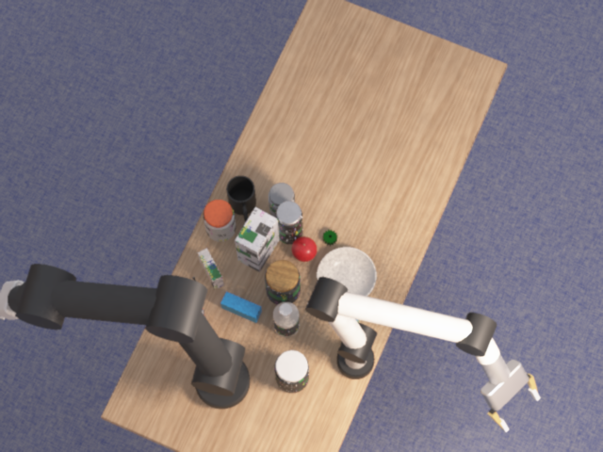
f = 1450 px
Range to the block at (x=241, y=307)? 3.54 m.
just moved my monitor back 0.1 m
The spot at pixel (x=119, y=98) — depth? 4.63 m.
